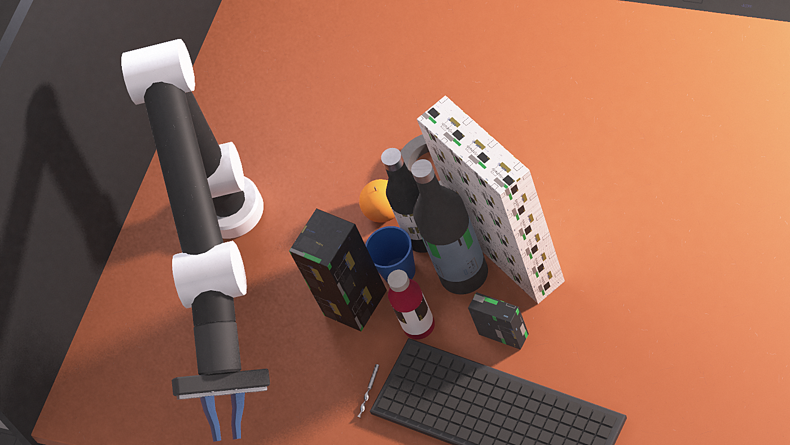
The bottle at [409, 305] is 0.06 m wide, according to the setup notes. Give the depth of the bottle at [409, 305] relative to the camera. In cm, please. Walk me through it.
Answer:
Physical size ≈ 6.0 cm (your figure)
Endpoints: (394, 310), (423, 297)
Apparent size = √((423 − 394)² + (310 − 297)²) = 32 px
Focal length ≈ 1970 px
Distance = focal length × physical size / apparent size = 1970 × 6.0 / 32 = 369.4 cm
